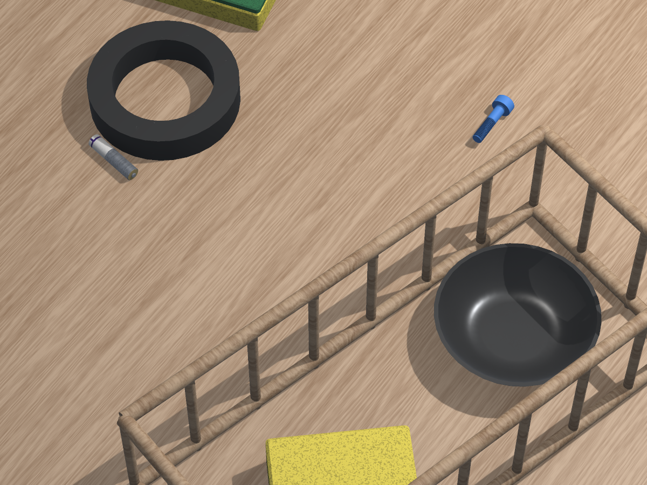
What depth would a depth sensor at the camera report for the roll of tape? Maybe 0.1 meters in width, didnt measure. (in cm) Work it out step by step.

Actual span ≈ 11.2 cm
Edge pixels: (87, 95), (239, 86)
Span in pixels = sqrt((239 - 87)^2 + (95 - 86)^2) = 152 px
Focal length ≈ 2040 px
Distance = focal length * actual span / span in pixels = 2040 * 11.2 / 152 = 150.3 cm
